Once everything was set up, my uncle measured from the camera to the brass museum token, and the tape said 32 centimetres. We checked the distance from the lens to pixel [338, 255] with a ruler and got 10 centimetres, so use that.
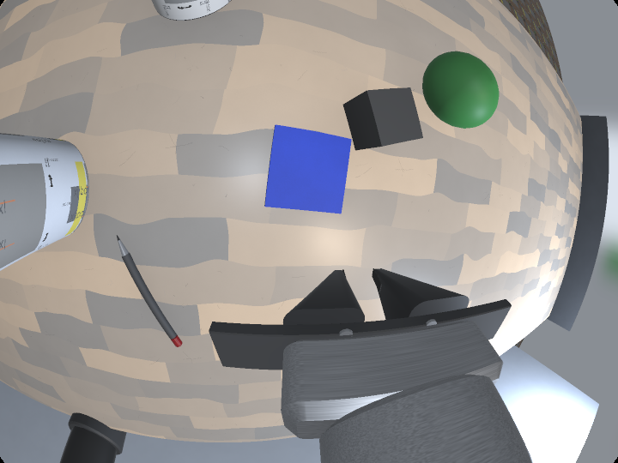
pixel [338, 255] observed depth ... 10 centimetres
